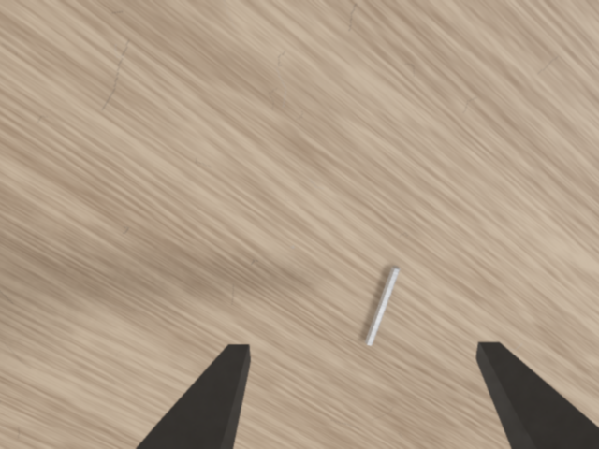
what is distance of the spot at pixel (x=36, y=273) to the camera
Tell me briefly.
Around 172 mm.
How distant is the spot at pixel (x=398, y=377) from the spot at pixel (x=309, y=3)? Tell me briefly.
About 139 mm, straight-line.
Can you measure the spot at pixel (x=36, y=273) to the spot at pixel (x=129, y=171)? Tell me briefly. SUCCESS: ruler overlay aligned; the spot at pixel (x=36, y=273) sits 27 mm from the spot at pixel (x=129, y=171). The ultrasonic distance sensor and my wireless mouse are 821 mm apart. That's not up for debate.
Using the given value, 27 mm.
